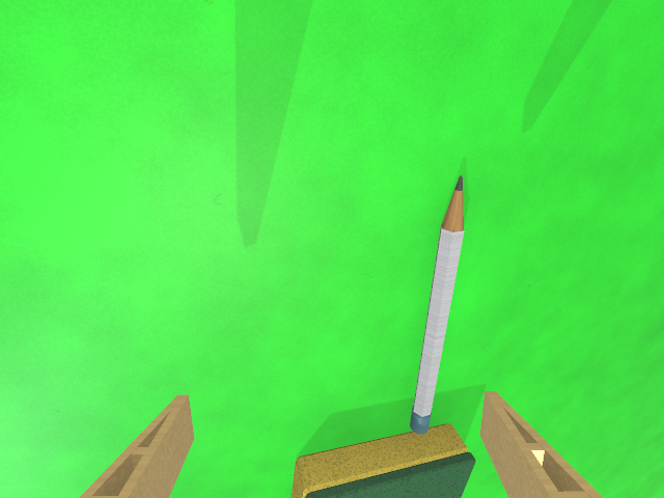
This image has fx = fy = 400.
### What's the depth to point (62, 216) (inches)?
Point (62, 216) sits about 4.9in away.

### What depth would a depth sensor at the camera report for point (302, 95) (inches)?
That's 5.1in.

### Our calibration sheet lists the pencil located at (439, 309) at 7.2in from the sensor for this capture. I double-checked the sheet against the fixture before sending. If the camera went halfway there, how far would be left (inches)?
Going by the figure you gave, it's 3.6in.

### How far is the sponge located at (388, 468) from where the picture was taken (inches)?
The depth is 8.4in.

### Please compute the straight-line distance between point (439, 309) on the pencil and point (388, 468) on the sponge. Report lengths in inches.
3.7in

